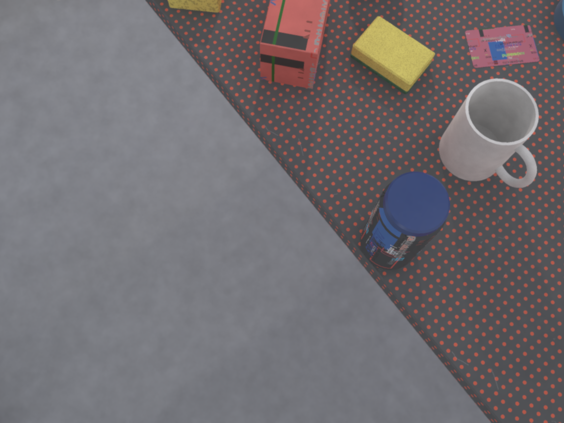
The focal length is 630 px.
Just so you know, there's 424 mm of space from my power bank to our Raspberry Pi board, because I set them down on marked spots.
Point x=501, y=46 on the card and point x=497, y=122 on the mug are 126 mm apart.
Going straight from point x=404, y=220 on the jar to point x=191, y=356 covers 1136 mm.
